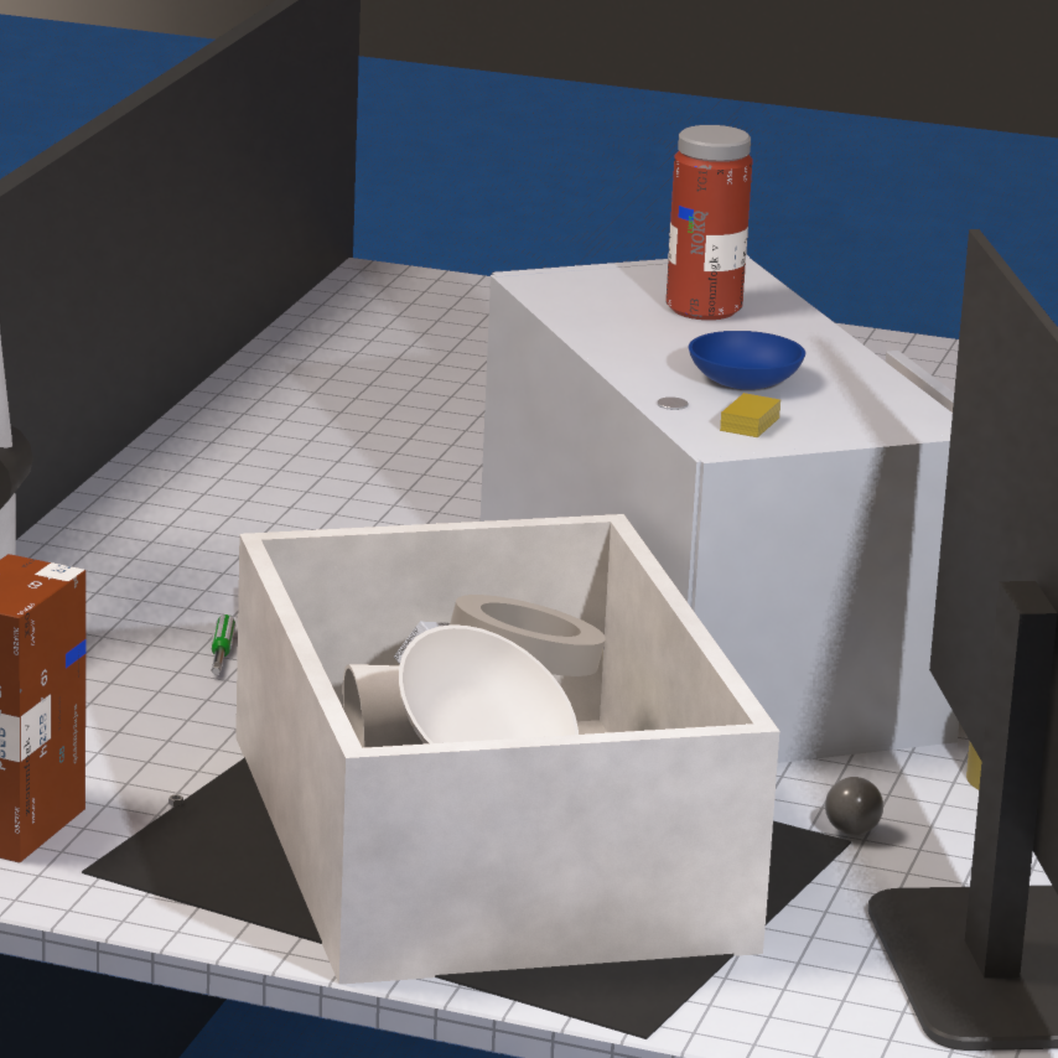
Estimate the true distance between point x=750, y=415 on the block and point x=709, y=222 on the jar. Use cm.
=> Straight line: 27 centimeters.
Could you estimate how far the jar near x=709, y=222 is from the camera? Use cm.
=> Somewhere near 319 centimeters.
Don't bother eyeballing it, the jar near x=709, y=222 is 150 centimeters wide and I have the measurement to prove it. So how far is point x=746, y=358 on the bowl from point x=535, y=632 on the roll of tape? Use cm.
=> It comes to 37 centimeters.
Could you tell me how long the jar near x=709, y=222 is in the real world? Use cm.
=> Probably 16 centimeters.
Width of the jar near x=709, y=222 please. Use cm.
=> It looks closer to 6 centimeters, so I'd double-check that 150 centimeters.
